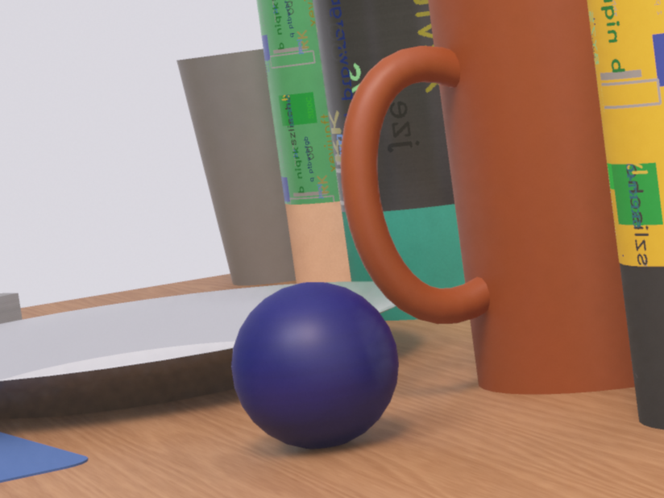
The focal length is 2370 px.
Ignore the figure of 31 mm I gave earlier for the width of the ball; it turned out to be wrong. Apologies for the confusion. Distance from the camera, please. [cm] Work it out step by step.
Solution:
Real span ≈ 4.2 cm
Endpoints: (256, 424), (373, 307)
Apparent span = √((373 − 256)² + (424 − 307)²) = 165 px
Depth = focal length × real span / apparent span = 2370 × 4.2 / 165 = 60.3 cm
